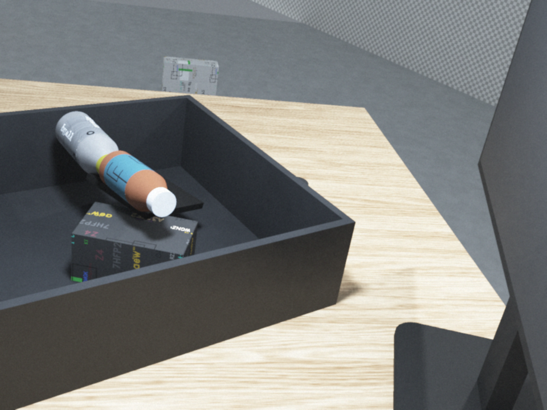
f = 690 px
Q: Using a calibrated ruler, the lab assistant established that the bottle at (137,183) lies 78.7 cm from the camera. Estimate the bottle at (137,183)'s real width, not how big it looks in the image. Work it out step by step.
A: Depth ≈ 78.7 cm (given)
Endpoints: (126, 200), (149, 168)
Size in the image = sqrt((149 - 126)^2 + (200 - 168)^2) = 39 px
Physical size = depth * size in the image / focal length = 78.7 * 39 / 690 = 4.4 cm
